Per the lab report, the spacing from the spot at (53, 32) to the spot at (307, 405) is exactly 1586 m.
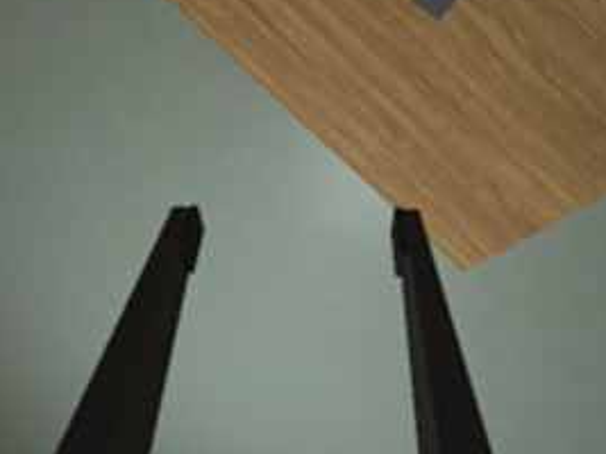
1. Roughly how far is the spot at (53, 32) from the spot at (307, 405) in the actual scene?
I think there's been a mix-up: it looks like 1586 mm, not 1586 m.
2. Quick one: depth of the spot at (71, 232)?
1856 mm
